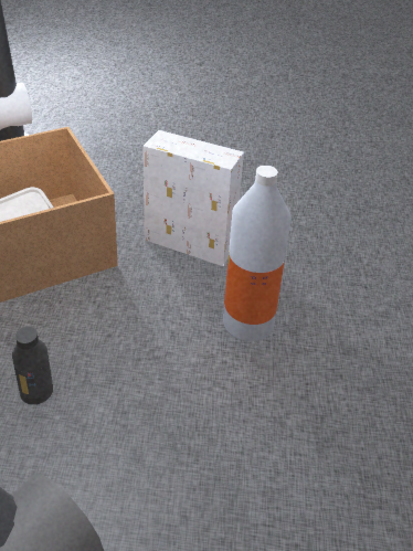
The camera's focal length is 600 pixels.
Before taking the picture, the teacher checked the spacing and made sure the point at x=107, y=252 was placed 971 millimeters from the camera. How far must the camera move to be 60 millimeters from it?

Going by the figure you gave, it's 911 millimeters.

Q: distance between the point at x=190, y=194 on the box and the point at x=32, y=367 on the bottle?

I get 358 millimeters.

